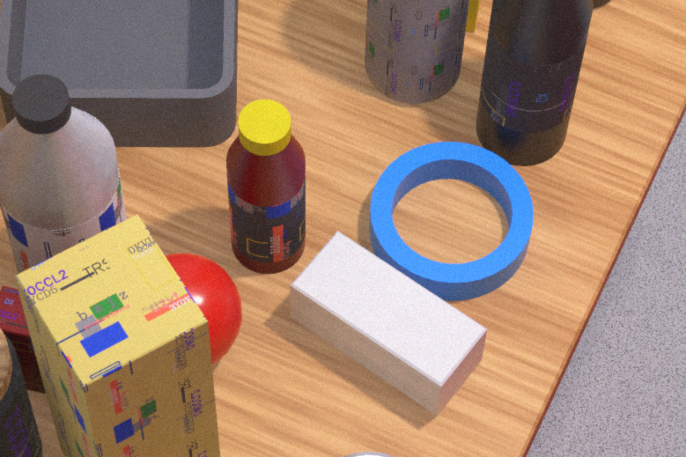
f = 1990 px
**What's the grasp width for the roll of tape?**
105 mm

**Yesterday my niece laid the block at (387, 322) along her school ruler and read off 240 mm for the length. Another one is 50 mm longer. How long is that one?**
290 mm

